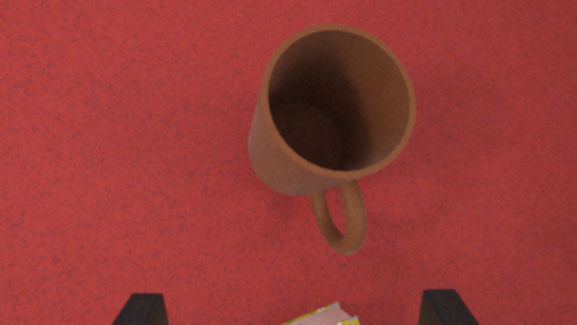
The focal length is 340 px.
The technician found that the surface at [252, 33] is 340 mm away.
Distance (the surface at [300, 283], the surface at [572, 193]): 312 mm.
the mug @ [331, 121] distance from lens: 333 mm.
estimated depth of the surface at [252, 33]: 340 mm.
